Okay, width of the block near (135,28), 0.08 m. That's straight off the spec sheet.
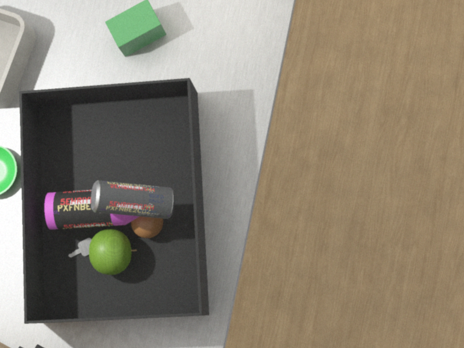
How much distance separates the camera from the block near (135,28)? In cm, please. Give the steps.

True size ≈ 8.0 cm (as stated)
Endpoints: (114, 39), (157, 16)
Apparent size = √((157 - 114)² + (39 - 16)²) = 49 px
Focal length ≈ 1020 px
Depth = focal length · true size / apparent size = 1020 · 8.0 / 49 = 166.5 cm
